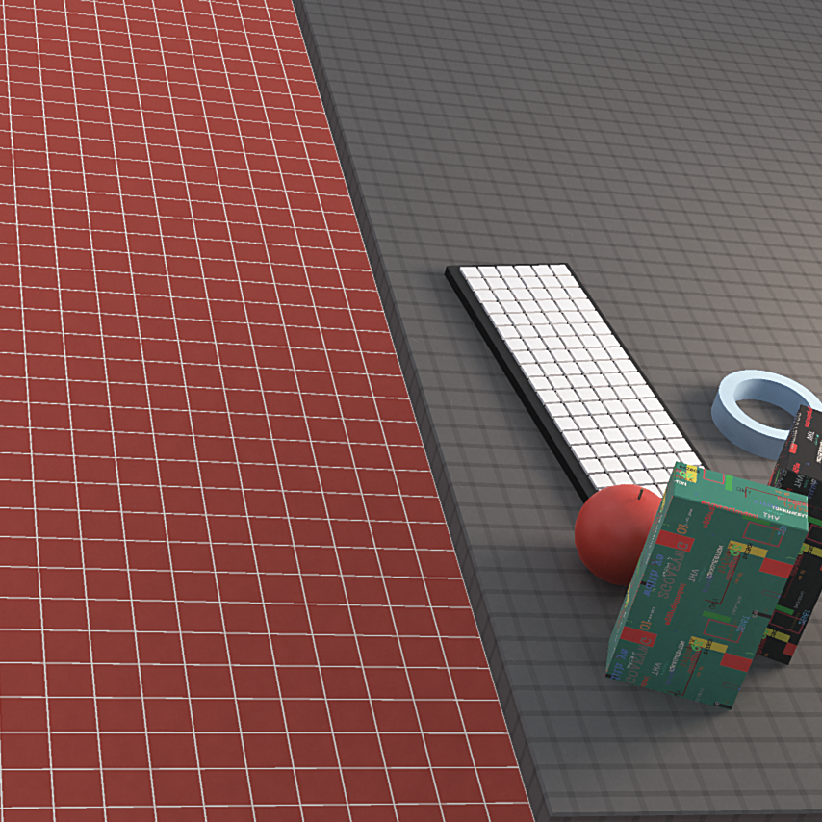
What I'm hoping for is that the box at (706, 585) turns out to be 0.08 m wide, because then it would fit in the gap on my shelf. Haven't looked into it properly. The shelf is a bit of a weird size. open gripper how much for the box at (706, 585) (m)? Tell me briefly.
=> That'd be about 0.1 m.
